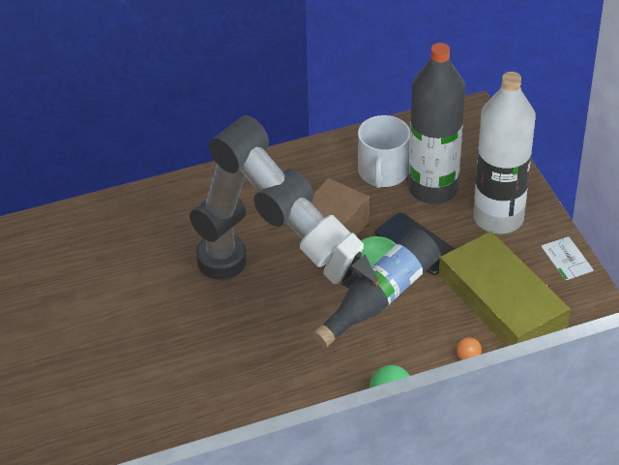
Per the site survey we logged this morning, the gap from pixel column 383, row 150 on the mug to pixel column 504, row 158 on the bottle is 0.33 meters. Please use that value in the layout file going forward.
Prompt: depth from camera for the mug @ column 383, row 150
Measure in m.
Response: Approx. 3.78 meters

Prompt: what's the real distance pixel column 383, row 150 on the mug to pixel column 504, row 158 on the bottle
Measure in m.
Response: 0.33 meters

